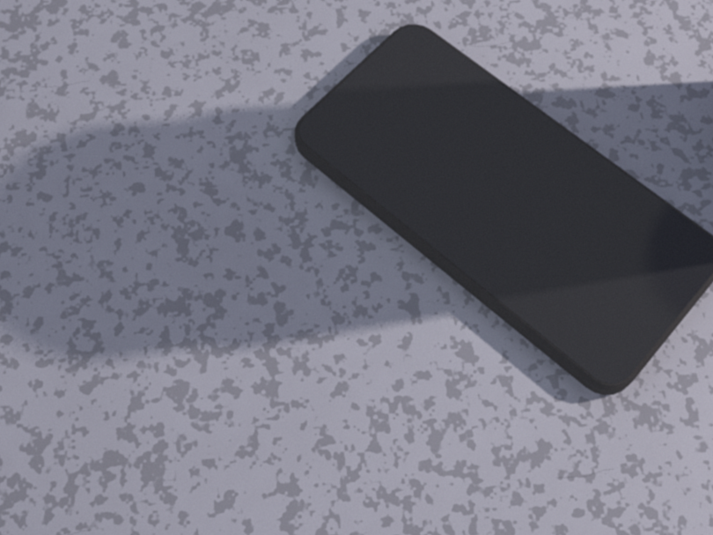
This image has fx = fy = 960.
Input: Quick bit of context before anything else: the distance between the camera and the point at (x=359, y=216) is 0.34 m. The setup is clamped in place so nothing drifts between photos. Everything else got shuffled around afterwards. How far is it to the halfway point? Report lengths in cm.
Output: 17 centimeters
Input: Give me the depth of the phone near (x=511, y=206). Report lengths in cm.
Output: Approximately 33.3 centimeters
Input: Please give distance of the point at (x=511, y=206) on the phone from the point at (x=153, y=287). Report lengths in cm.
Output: Approximately 12.7 centimeters
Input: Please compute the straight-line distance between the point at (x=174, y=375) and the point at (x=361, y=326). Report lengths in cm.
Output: Approximately 6.4 centimeters
